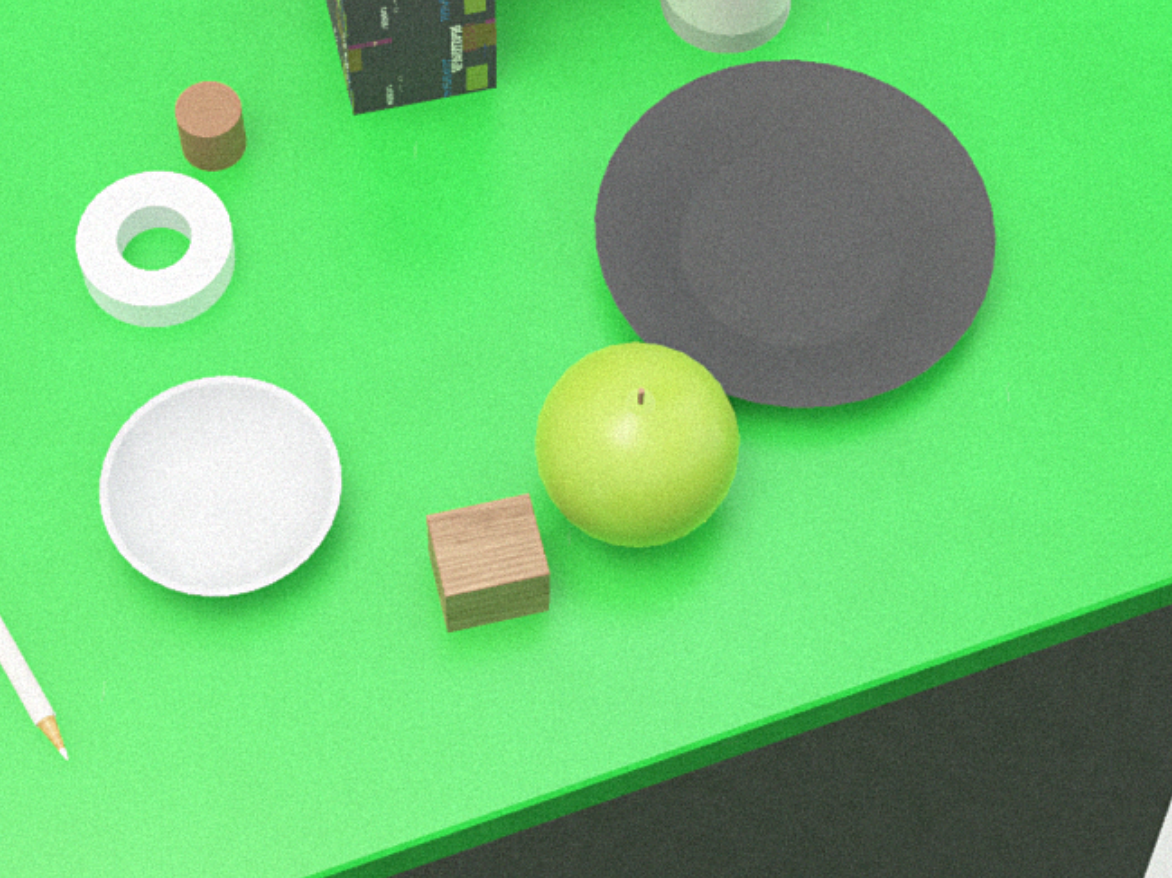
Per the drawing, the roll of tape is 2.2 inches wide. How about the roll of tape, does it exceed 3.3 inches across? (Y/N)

N.

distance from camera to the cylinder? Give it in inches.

About 42.8 inches.

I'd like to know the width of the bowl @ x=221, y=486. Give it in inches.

About 3.3 inches.

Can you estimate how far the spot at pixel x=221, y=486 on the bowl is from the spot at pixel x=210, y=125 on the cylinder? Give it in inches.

About 5.5 inches.

